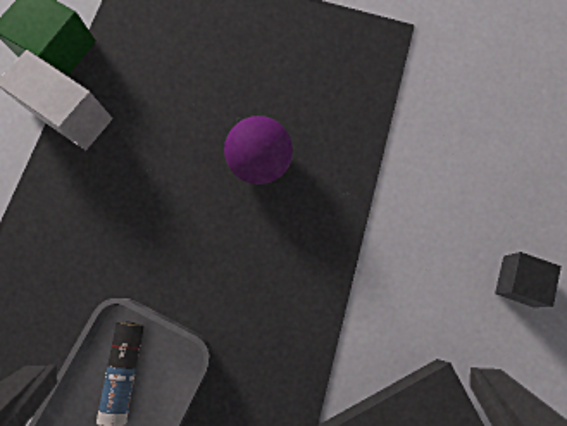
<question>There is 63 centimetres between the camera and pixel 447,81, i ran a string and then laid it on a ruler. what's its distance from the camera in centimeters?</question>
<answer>63 centimeters.</answer>
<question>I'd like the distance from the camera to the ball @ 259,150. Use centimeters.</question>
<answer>53.1 centimeters.</answer>
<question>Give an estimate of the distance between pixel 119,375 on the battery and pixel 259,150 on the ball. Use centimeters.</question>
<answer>26.2 centimeters.</answer>
